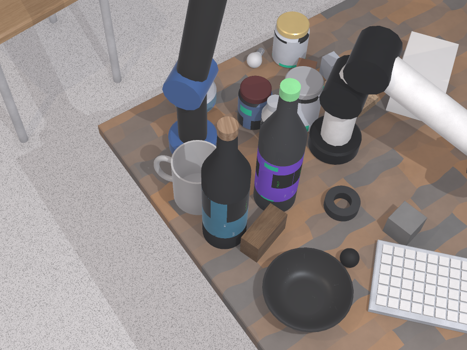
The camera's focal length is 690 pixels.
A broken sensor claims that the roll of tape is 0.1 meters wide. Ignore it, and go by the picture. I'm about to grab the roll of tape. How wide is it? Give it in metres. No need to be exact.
I'd estimate 0.06 meters.
